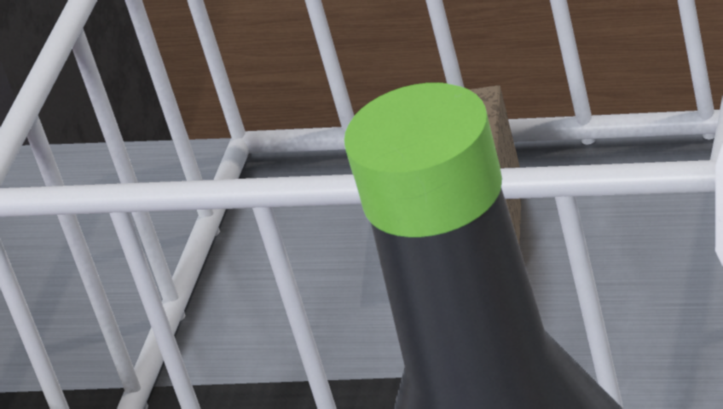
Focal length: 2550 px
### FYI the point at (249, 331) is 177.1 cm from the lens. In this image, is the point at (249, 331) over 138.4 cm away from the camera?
yep

